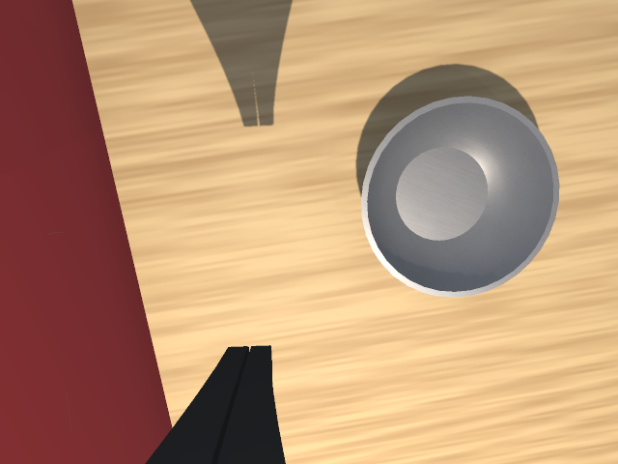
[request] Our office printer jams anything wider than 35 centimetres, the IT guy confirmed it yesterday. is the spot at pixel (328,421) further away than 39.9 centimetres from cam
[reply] no
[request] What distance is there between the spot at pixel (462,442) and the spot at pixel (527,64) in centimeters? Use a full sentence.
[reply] A string stretched from the spot at pixel (462,442) to the spot at pixel (527,64) would measure 22.9 centimetres.
